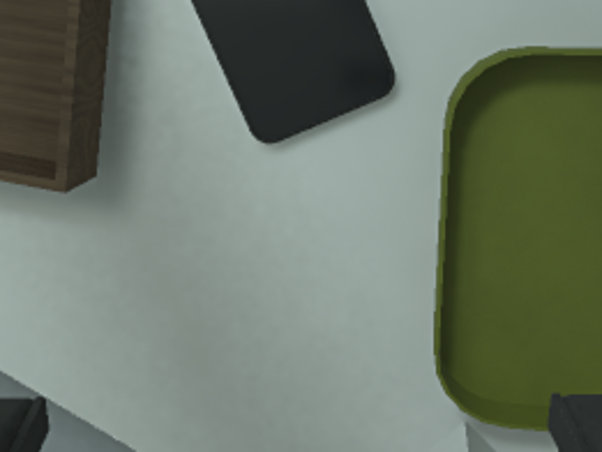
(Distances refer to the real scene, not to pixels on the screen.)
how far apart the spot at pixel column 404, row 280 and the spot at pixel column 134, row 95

~6.6 inches

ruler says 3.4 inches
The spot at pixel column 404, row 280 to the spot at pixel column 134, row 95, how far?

3.4 inches

